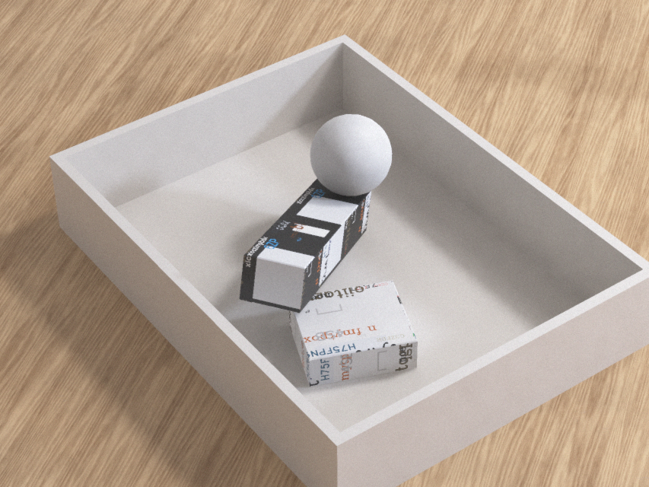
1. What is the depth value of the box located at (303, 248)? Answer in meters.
1.3 metres
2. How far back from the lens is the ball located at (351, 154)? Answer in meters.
1.37 metres
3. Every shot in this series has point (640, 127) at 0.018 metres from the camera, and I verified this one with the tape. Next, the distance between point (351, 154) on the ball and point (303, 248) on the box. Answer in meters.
0.11 metres
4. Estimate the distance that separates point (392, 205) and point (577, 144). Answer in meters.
0.19 metres
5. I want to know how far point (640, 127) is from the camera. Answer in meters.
Roughly 1.55 metres. The 0.018 metres figure must have the wrong number or unit.
